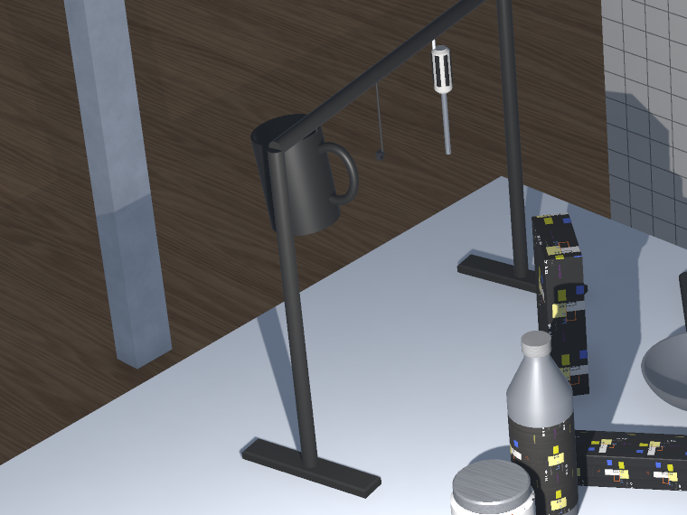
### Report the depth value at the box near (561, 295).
307 cm

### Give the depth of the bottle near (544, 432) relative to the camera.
287 cm

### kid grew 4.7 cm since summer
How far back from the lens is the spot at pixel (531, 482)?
290 cm

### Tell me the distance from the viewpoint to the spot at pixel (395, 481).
303 cm

